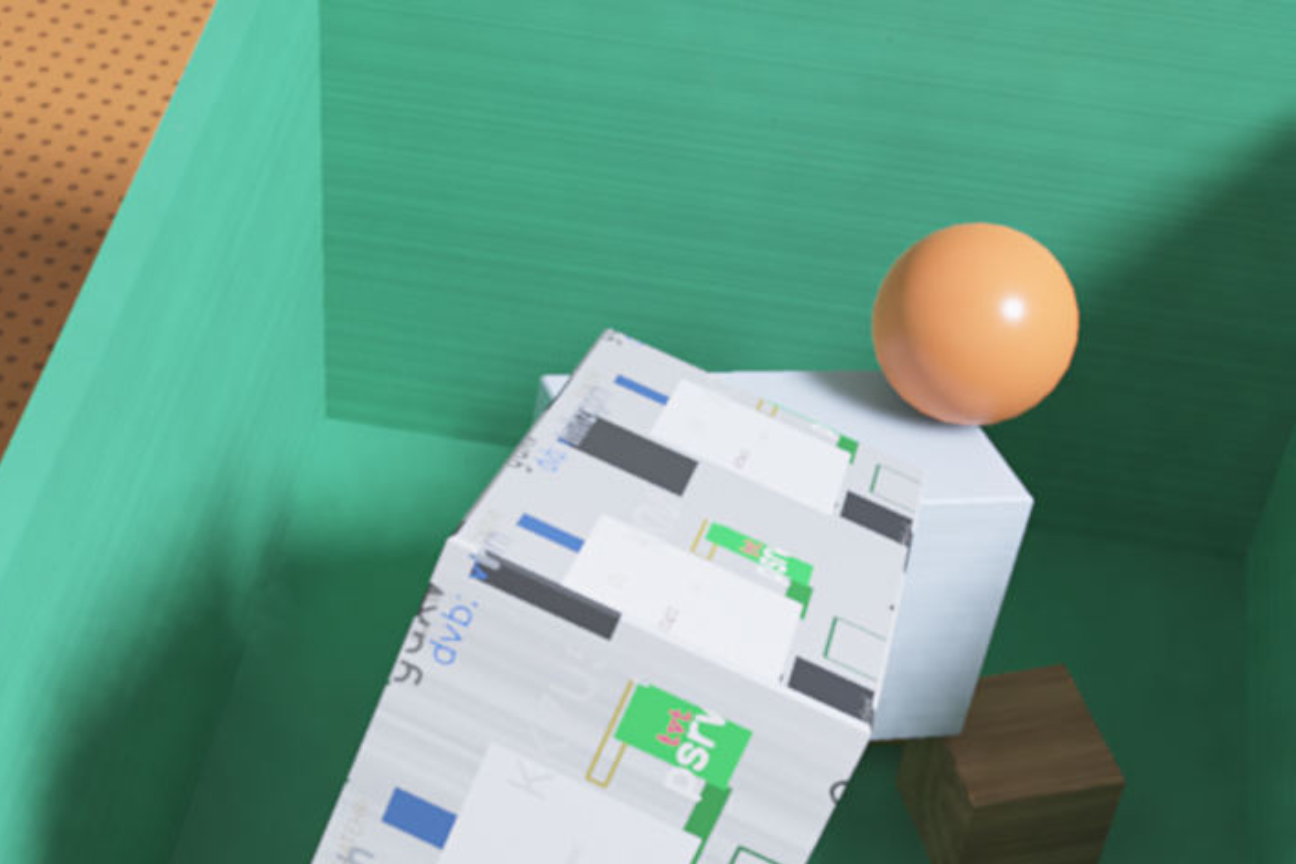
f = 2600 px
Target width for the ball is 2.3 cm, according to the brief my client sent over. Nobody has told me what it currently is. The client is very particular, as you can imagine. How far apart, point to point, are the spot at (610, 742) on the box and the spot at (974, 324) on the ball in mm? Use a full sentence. The direct distance between the spot at (610, 742) on the box and the spot at (974, 324) on the ball works out to 192 millimetres.
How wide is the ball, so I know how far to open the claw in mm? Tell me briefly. The width of the ball is 41 millimetres.
